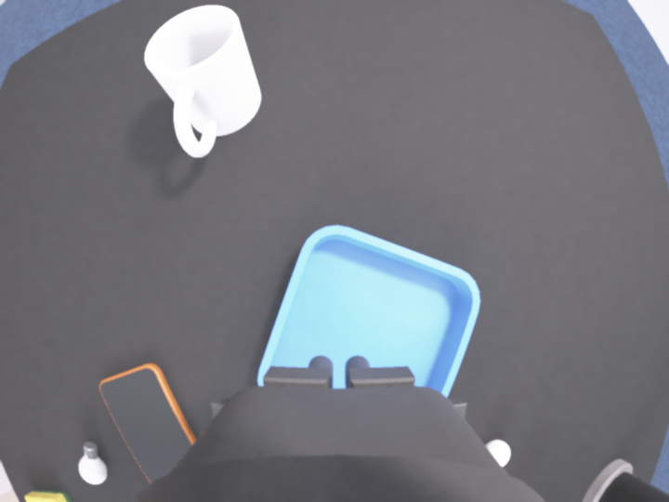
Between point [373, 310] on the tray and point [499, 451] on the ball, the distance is 164mm.
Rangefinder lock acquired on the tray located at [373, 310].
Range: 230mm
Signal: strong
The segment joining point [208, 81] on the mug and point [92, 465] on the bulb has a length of 366mm.
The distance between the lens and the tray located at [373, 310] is 230mm.
